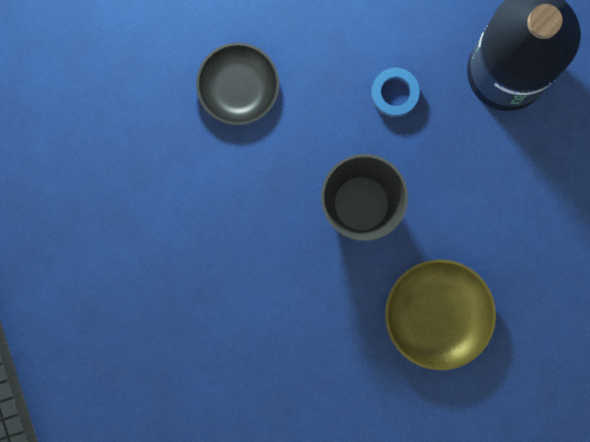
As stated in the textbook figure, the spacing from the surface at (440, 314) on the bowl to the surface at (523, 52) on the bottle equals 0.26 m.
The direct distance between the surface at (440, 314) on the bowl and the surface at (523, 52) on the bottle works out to 0.26 m.
